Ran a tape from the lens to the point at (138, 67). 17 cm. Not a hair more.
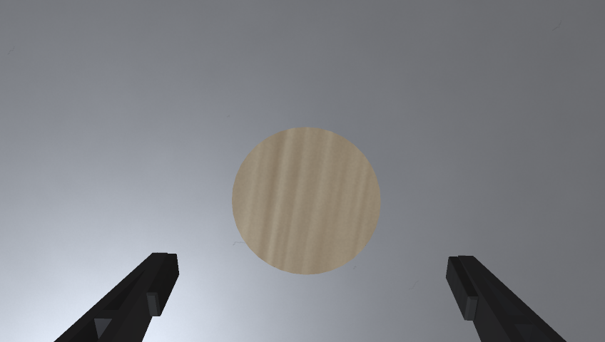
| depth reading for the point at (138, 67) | 17 cm. |
